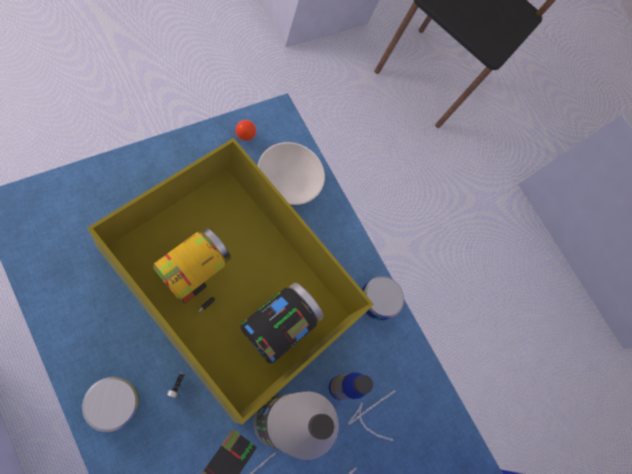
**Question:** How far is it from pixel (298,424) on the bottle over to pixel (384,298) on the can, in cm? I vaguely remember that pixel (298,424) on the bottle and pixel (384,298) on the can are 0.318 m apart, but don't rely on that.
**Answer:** approx. 39.9 centimetres

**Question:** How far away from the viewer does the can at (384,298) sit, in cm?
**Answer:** approx. 98.8 centimetres

